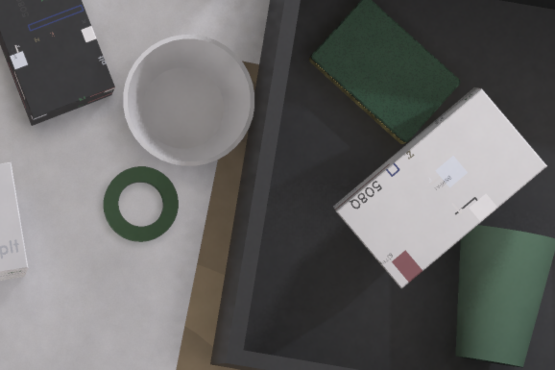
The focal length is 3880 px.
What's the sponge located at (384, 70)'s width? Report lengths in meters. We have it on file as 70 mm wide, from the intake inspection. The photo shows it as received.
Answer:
0.07
